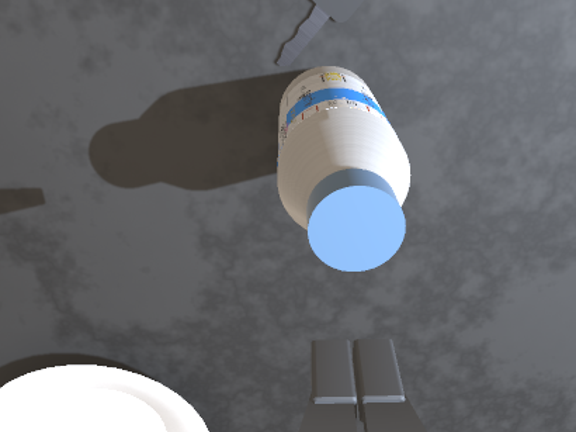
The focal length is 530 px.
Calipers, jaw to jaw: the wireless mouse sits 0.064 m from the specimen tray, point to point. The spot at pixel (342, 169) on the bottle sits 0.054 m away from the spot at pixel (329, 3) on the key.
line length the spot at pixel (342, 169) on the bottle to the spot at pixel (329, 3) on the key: 0.054 m
